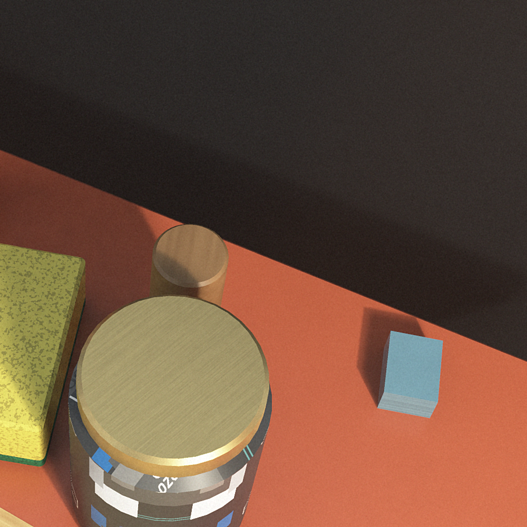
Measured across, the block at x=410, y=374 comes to 2.9 centimetres.
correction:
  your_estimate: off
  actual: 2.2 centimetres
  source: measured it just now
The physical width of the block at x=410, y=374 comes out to 2.2 centimetres.
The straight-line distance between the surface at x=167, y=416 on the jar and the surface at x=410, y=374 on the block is 13.5 centimetres.
